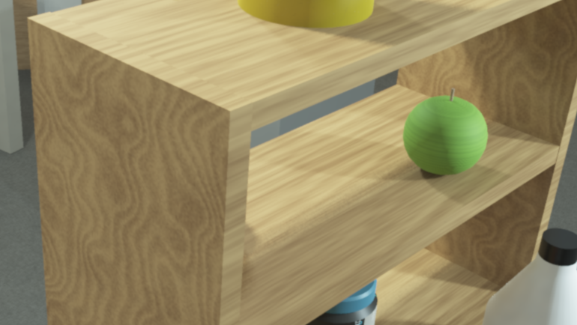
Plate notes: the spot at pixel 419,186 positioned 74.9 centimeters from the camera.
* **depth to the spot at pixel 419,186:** 74.9 centimeters
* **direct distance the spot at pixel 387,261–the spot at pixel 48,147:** 24.6 centimeters
